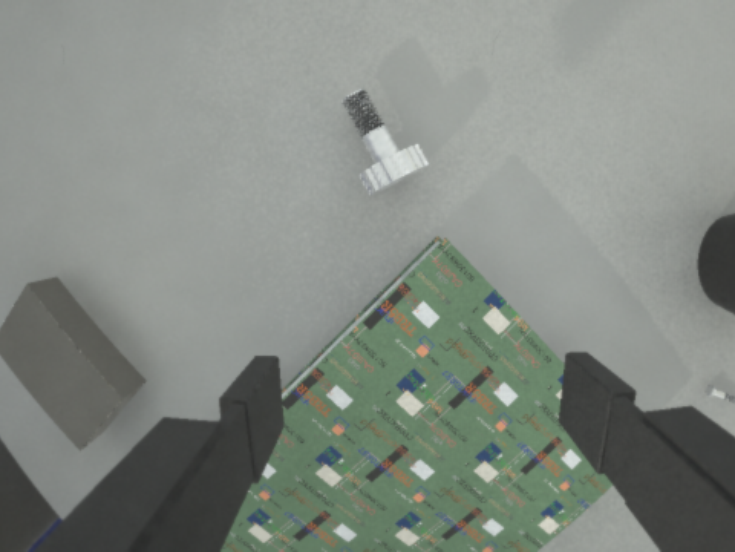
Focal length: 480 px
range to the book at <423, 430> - 19.9 centimetres
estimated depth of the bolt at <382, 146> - 19.1 centimetres
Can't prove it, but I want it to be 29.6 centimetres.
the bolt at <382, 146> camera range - 19.1 centimetres
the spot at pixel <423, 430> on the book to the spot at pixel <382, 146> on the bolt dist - 12.1 centimetres
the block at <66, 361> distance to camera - 19.7 centimetres
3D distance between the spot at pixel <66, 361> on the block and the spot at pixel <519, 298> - 21.9 centimetres
